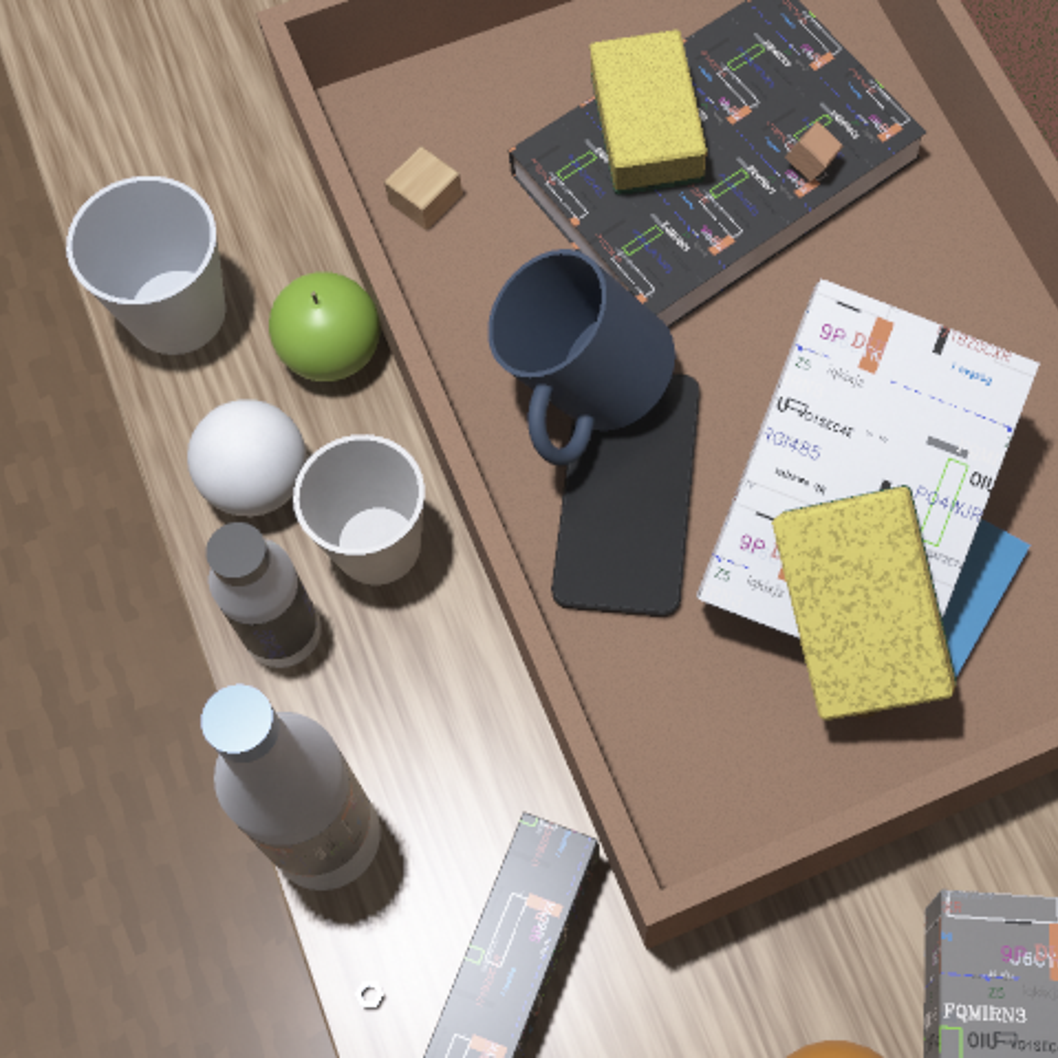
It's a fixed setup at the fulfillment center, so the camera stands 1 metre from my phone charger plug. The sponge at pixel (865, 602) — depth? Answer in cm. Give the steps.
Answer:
Actual size ≈ 7.4 cm
Edges: (797, 620), (932, 588)
Size in the image = √((932 − 797)² + (620 − 588)²) = 139 px
Focal length ≈ 1790 px
Depth = focal length × actual size / size in the image = 1790 × 7.4 / 139 = 95.3 cm
